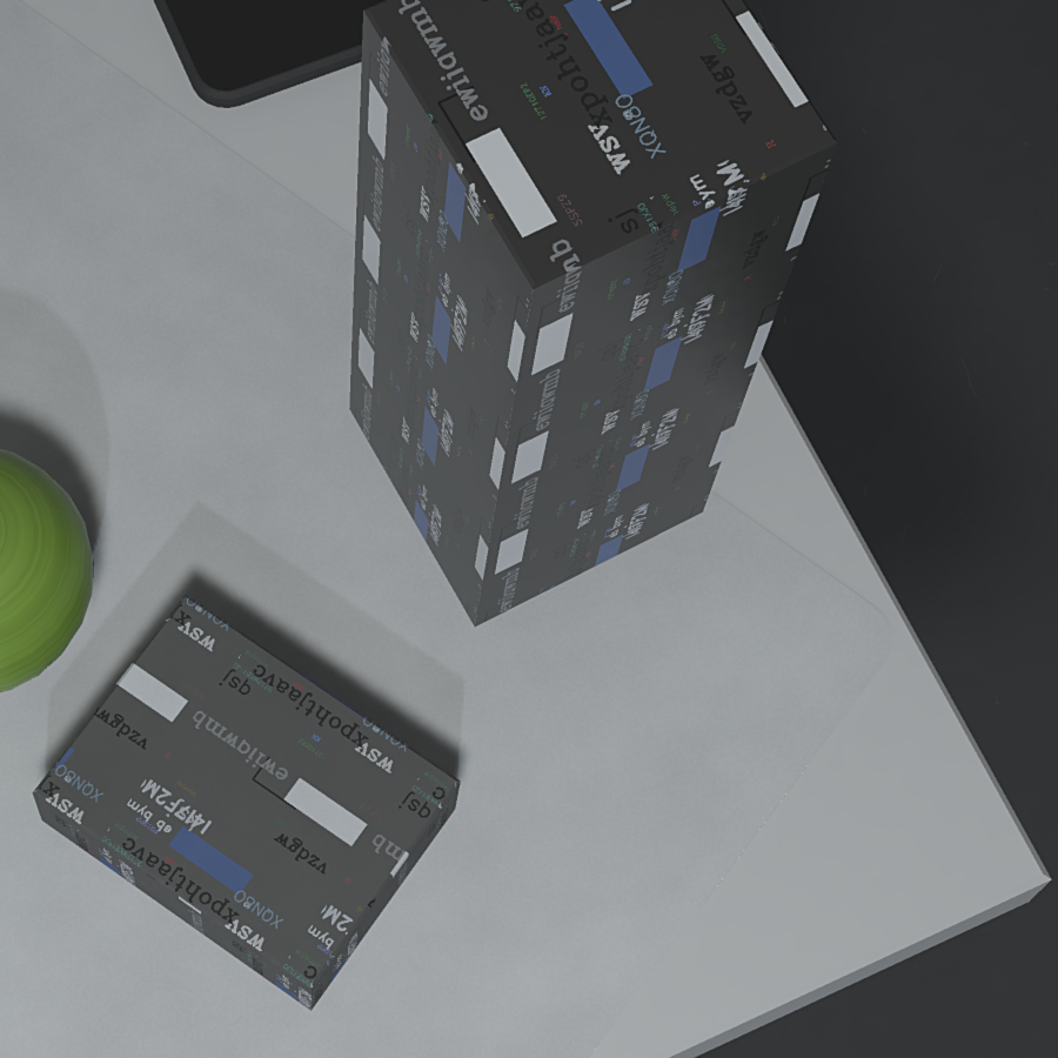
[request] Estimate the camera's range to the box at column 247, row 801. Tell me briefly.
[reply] Estimated at 70.5 centimetres.
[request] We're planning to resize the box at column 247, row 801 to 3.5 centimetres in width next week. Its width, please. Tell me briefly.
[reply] 8.7 centimetres or so.
